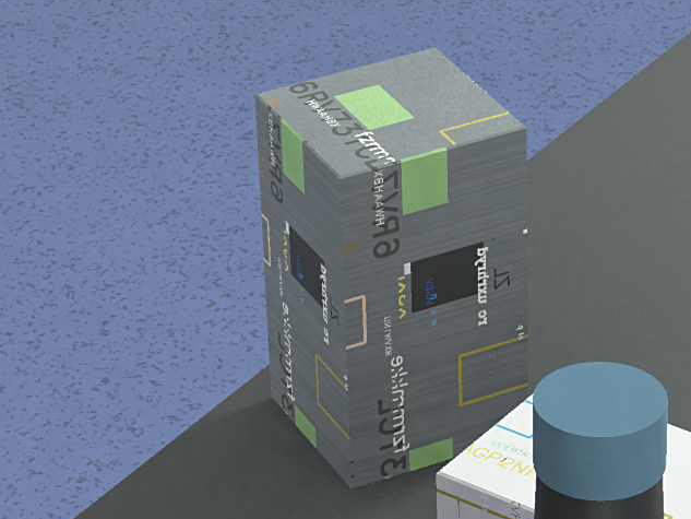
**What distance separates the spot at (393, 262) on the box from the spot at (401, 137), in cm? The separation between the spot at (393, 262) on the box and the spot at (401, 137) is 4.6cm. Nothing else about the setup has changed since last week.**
I get 4.6 centimeters.

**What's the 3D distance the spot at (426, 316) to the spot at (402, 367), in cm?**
2.2 centimeters

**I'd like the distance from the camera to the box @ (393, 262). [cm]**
It's 117.4 centimeters away.

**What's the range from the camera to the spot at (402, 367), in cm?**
It's 119.9 centimeters away.

